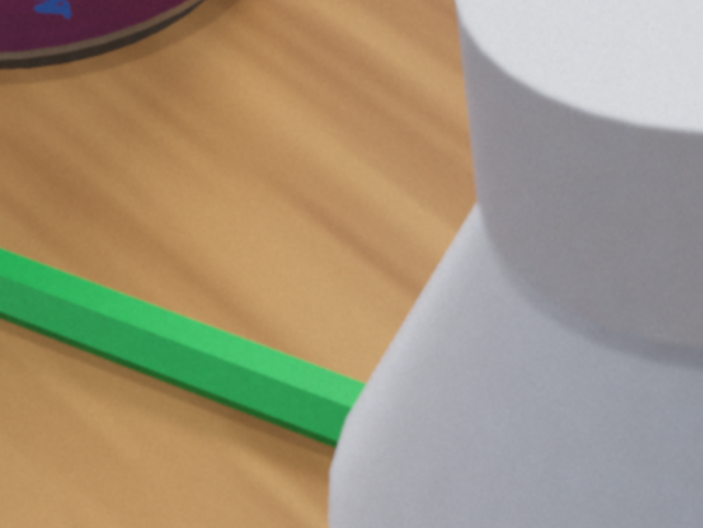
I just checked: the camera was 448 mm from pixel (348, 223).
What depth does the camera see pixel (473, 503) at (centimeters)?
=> 22.7 cm
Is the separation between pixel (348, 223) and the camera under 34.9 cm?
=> no
